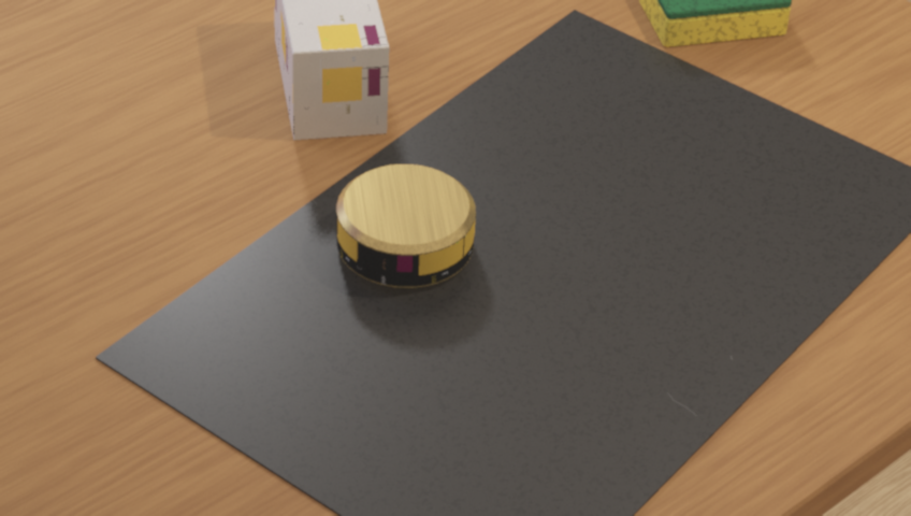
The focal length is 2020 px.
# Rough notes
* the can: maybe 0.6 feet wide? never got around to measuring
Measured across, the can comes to 0.3 feet.
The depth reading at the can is 4 feet.
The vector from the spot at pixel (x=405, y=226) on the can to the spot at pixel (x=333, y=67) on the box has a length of 0.5 feet.
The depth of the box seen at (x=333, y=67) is 4.3 feet.
